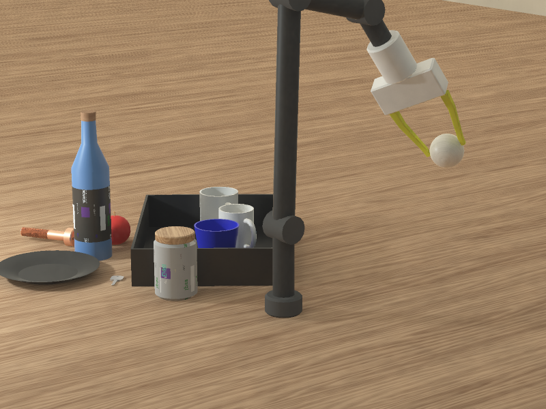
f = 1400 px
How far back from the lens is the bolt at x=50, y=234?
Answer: approx. 293 cm
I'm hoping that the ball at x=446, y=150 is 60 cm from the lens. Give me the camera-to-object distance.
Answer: approx. 268 cm
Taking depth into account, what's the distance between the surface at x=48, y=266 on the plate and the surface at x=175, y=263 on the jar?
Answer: approx. 34 cm
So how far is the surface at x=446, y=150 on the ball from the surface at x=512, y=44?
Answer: approx. 295 cm
